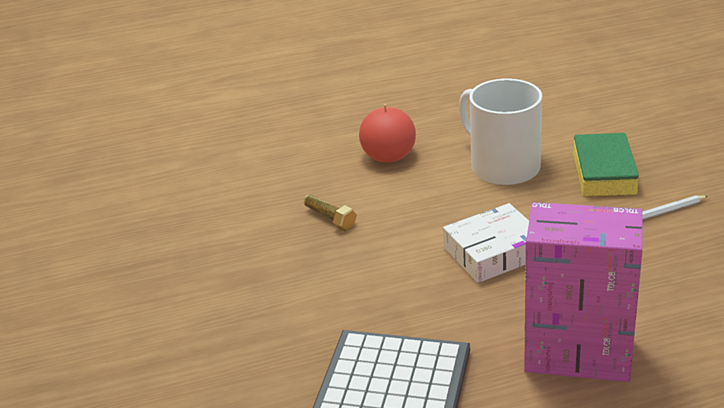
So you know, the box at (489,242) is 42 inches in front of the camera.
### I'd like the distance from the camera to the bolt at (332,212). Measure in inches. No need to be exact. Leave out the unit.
46

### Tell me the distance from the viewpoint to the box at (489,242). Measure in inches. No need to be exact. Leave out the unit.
42

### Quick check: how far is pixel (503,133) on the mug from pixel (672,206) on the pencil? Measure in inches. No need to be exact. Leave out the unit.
8

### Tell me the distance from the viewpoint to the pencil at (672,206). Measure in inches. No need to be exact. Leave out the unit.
44

